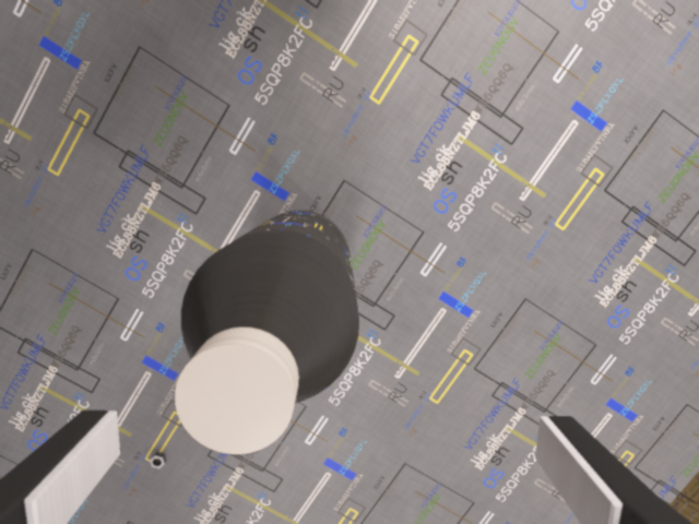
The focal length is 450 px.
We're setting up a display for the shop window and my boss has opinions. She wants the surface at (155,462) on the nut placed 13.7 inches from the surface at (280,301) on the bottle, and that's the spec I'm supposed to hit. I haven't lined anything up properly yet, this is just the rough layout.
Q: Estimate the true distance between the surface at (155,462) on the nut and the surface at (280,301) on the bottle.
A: roughly 10.4 inches
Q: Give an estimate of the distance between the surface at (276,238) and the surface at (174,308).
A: roughly 7.1 inches
